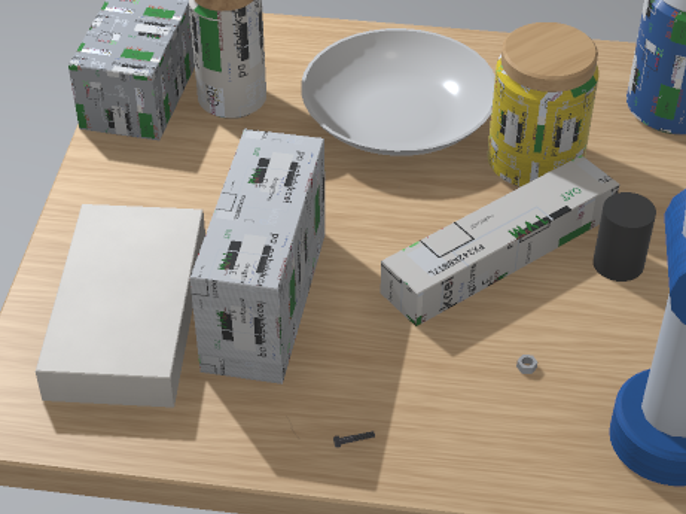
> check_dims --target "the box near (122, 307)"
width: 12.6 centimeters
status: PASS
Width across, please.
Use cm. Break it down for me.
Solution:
Actual size ≈ 12.6 cm (from the question)
No estimate is needed, so the answer is 12.6 cm.
